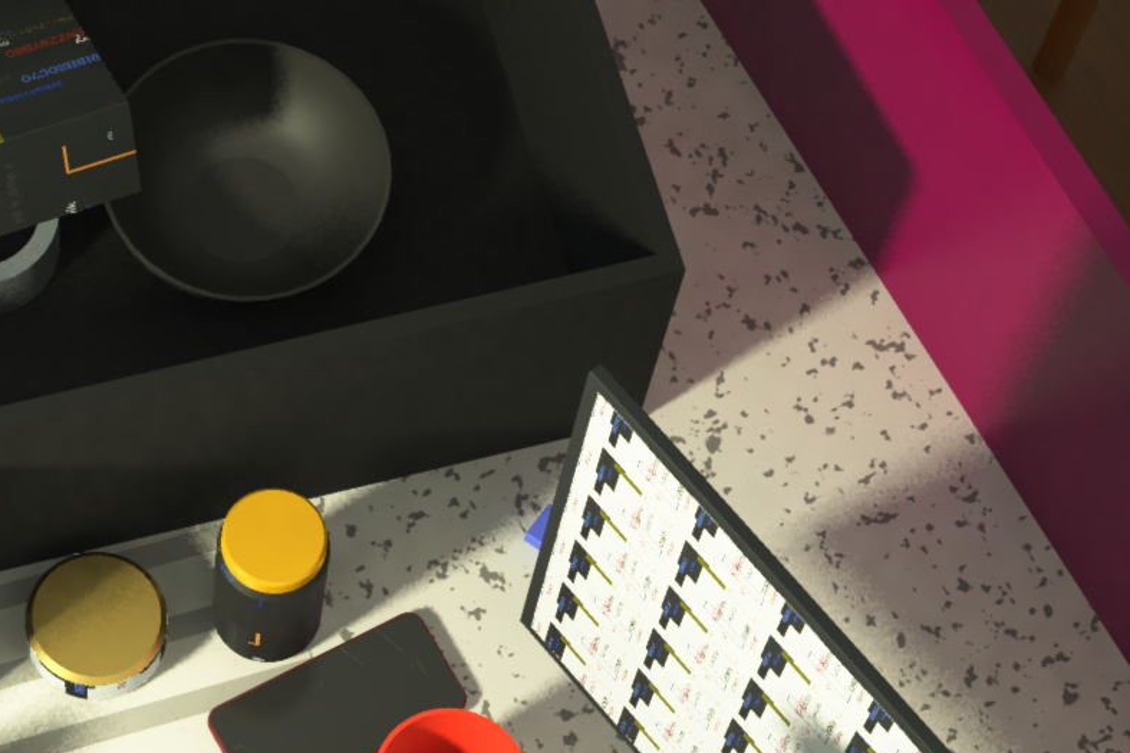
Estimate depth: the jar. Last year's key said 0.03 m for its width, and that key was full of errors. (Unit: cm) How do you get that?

Real size ~ 6.5 cm
Endpoints: (214, 571), (326, 579)
Size in the image = sqrt((326 - 214)**2 + (579 - 571)**2) = 112 px
Focal length ~ 3960 px
Distance from the camera = focal length * real size / size in the image = 3960 * 6.5 / 112 = 229.8 cm
